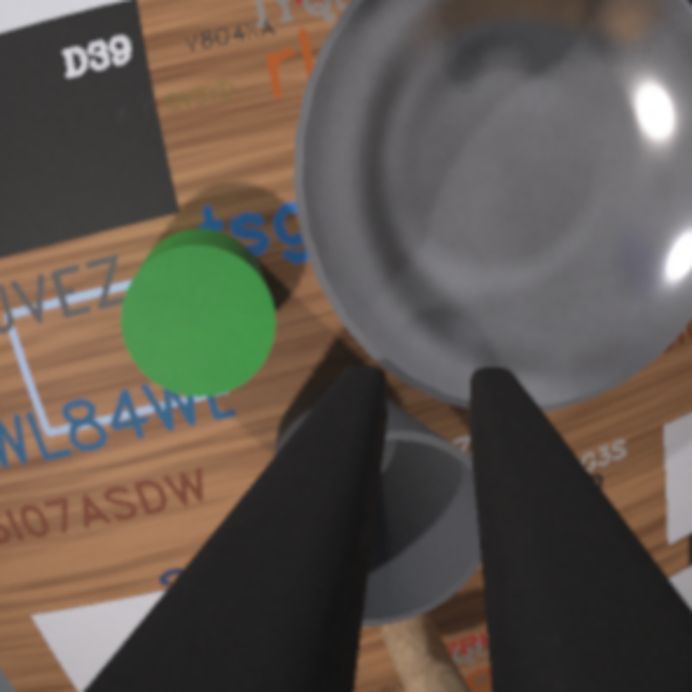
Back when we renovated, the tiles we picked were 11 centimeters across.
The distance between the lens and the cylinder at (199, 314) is 22 centimeters.
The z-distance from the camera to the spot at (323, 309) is 27 centimeters.
